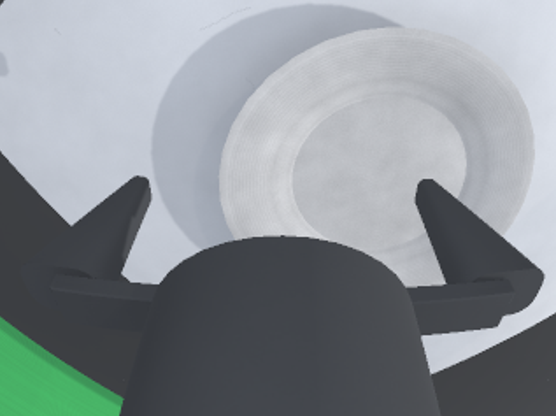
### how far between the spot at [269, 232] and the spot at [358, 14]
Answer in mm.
I get 129 mm.

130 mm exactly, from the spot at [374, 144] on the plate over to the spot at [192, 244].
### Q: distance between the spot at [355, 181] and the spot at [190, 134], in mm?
94 mm

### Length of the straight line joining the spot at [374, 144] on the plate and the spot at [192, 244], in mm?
The answer is 130 mm.

